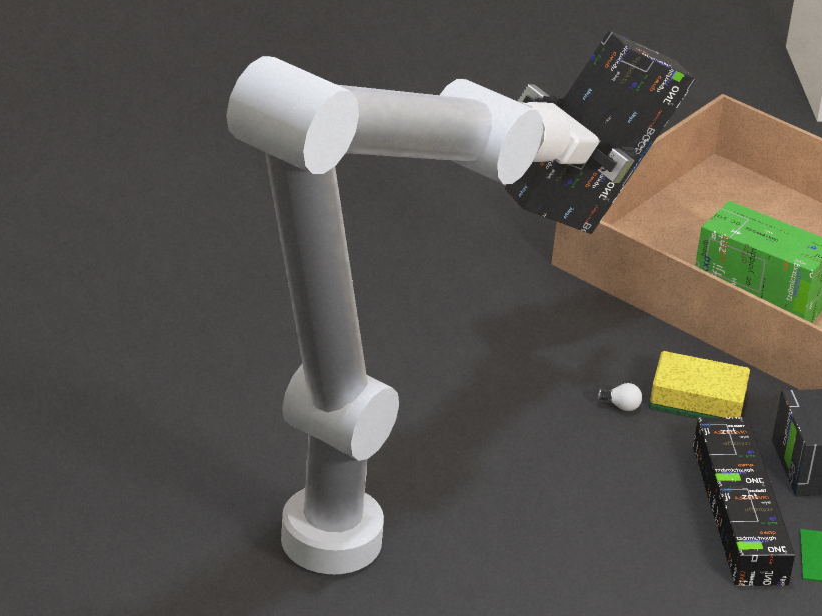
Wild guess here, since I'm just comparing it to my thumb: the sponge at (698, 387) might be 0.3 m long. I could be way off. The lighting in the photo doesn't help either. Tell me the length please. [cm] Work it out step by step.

Distance from the camera ≈ 236.0 cm
Edges: (654, 379), (744, 397)
Size in the image = √((744 - 654)² + (397 - 379)²) = 92 px
Focal length ≈ 2530 px
Real size = distance from the camera × size in the image / focal length = 236.0 × 92 / 2530 = 8.6 cm
